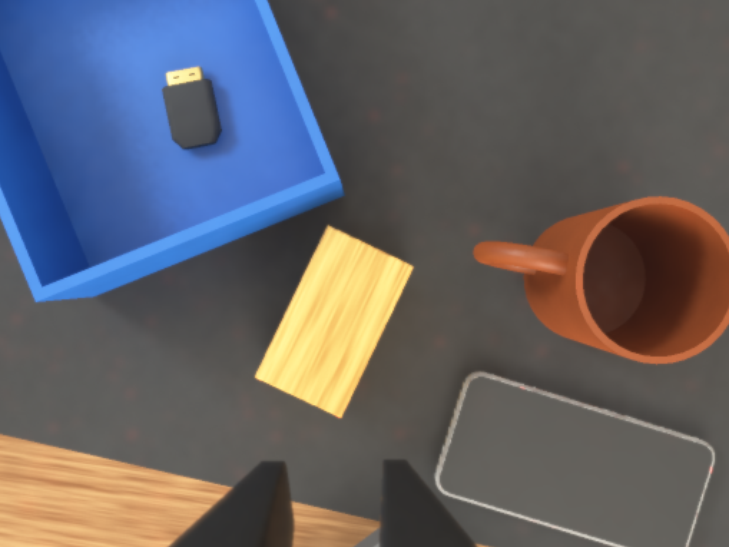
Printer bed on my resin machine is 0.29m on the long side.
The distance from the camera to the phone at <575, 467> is 0.406m.
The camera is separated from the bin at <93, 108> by 0.413m.
